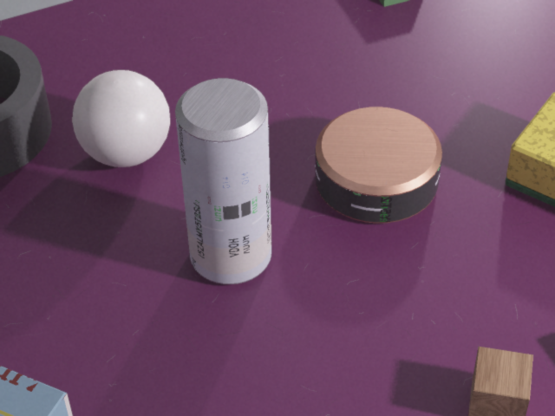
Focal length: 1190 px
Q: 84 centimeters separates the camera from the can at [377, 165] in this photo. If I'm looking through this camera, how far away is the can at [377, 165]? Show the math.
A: Depth ≈ 84.0 cm, as given
Answer: 84.0 cm
